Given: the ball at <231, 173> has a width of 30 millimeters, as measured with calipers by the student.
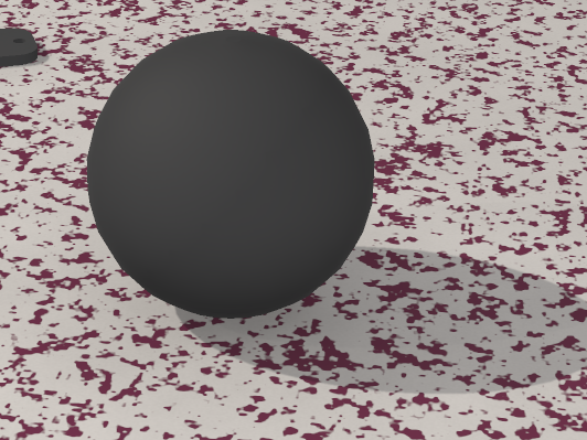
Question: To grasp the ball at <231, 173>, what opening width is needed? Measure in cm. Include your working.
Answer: Actual size ~ 3.0 cm (from the question)
So the width is 3.0 cm.
